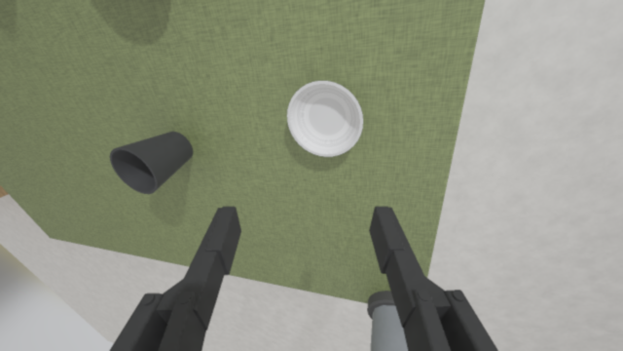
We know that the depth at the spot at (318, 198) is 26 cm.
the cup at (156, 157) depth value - 23 cm
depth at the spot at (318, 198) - 26 cm
